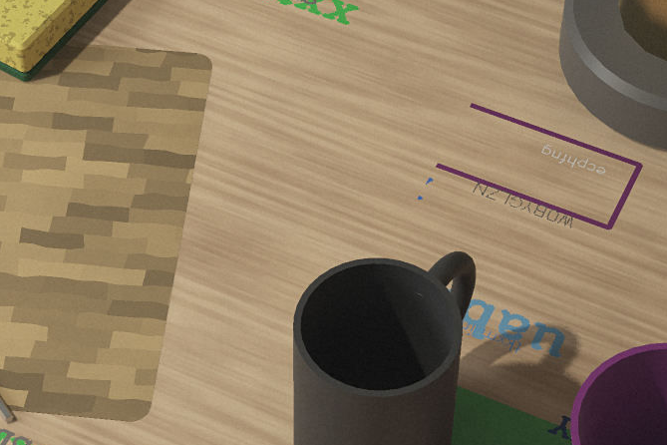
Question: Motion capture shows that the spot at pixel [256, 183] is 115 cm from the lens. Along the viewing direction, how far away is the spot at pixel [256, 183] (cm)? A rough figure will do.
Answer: 115 cm.

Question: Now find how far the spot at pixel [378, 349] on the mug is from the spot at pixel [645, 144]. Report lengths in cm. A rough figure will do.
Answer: 21 cm.

